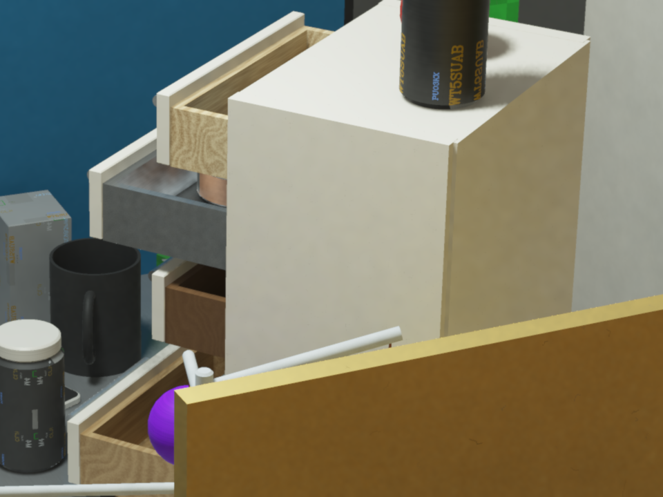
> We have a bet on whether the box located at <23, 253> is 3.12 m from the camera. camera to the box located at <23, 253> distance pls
2.67 m.
